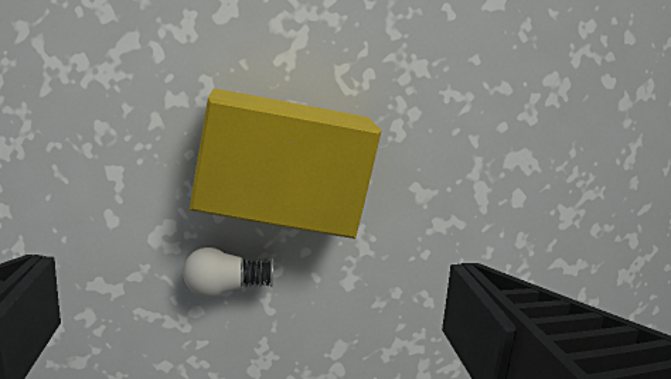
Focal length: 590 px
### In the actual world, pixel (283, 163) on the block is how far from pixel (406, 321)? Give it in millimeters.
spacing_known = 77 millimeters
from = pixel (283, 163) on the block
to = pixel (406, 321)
77 millimeters

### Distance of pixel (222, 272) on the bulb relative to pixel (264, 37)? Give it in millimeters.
69 millimeters

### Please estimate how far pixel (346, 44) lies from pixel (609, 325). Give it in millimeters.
119 millimeters

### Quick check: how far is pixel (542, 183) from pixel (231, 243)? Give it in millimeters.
102 millimeters

